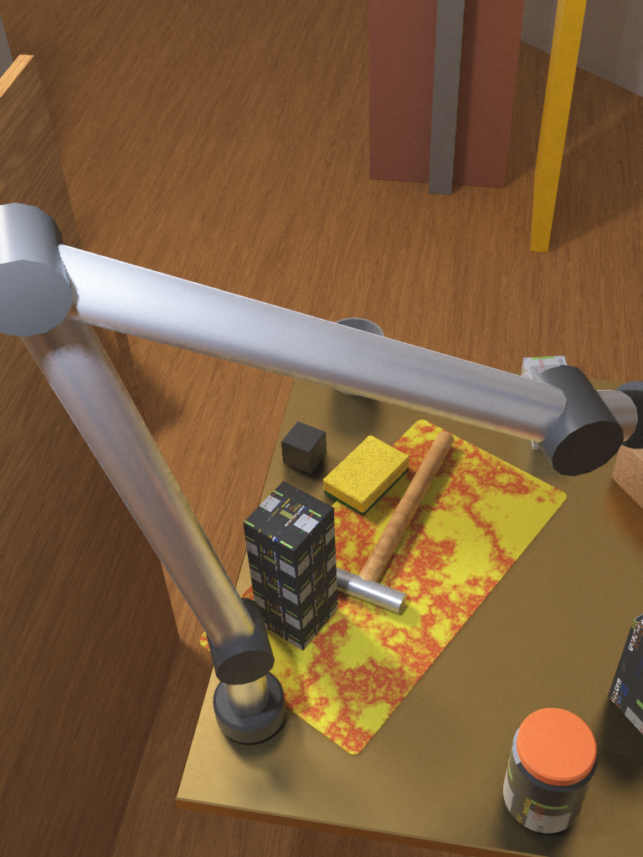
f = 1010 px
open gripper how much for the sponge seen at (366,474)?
2.9 inches
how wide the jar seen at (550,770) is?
3.2 inches
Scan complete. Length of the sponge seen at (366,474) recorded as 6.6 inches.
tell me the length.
6.6 inches
